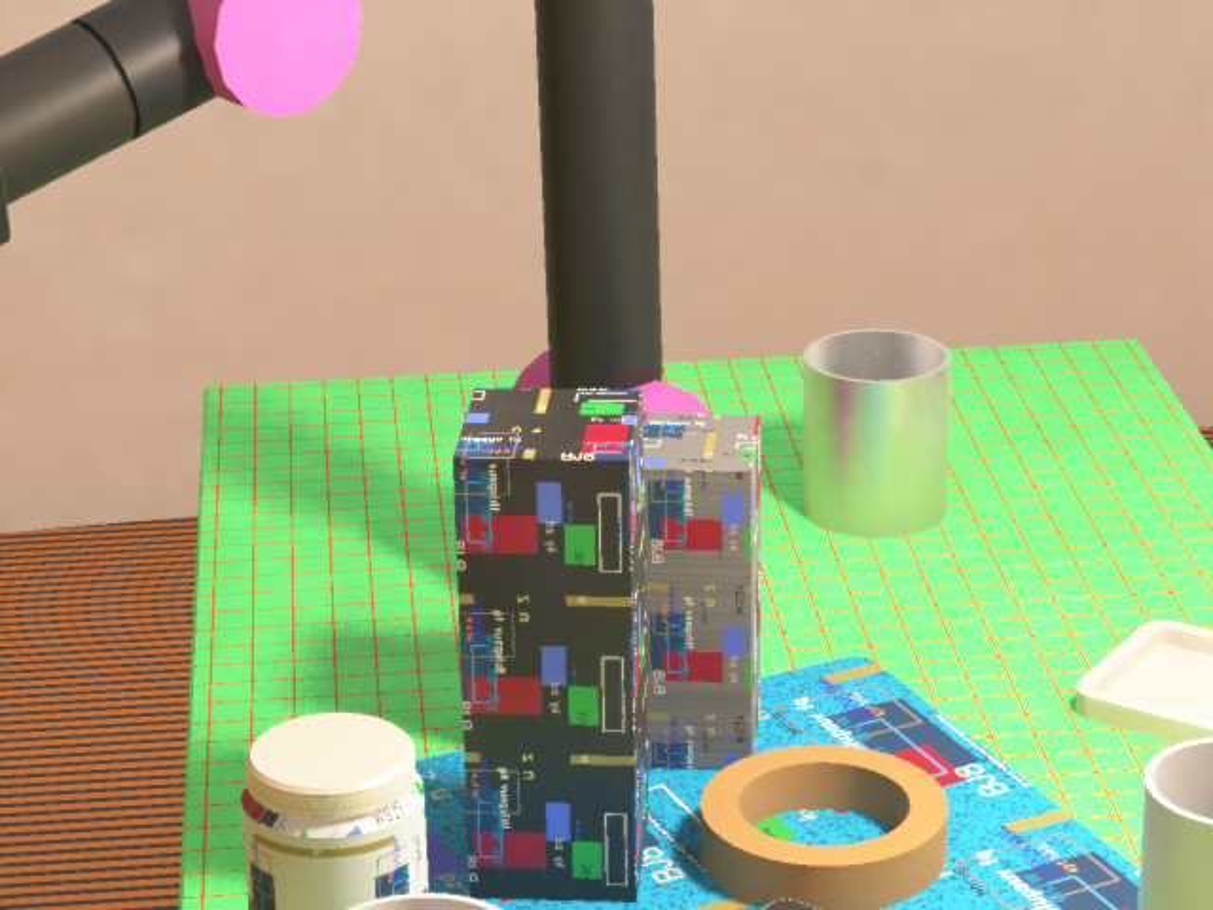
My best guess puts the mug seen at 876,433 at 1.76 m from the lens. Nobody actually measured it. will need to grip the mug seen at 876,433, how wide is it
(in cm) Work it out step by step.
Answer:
Depth ≈ 177.5 cm
Edge pixels: (805, 433), (949, 435)
Apparent span = √((949 − 805)² + (435 − 433)²) = 144 px
Focal length ≈ 3300 px
Physical span = depth × apparent span / focal length = 177.5 × 144 / 3300 = 7.7 cm
